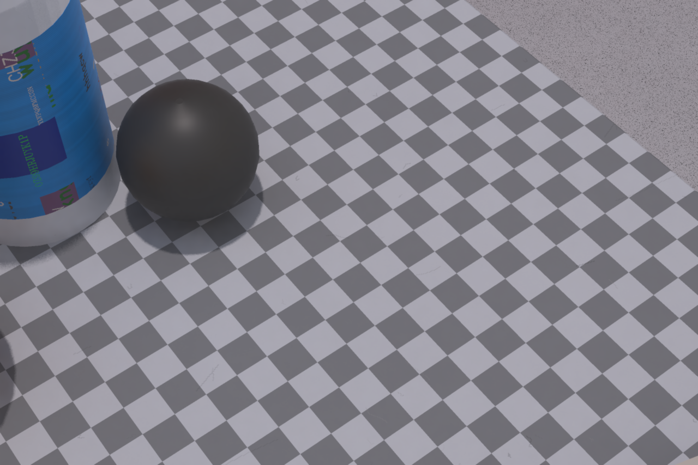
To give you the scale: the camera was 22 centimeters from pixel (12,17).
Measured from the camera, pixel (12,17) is 22 centimeters away.
